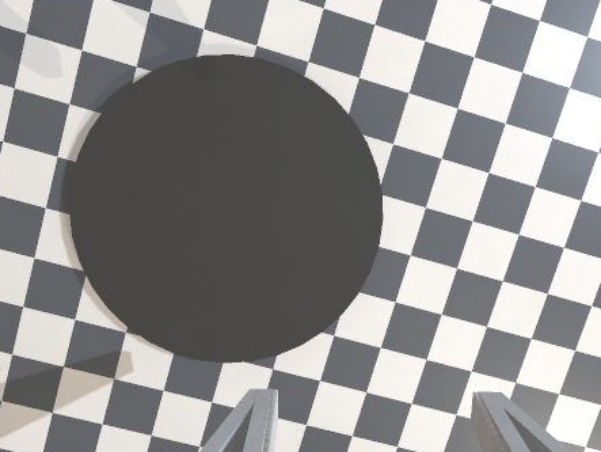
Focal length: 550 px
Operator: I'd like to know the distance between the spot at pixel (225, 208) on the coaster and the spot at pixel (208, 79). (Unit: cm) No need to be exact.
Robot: approx 4 centimeters
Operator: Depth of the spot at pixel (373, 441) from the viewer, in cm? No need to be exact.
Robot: Approximately 19 centimeters.
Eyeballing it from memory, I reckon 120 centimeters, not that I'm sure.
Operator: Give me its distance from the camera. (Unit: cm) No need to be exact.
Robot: I'd estimate 19 centimeters.
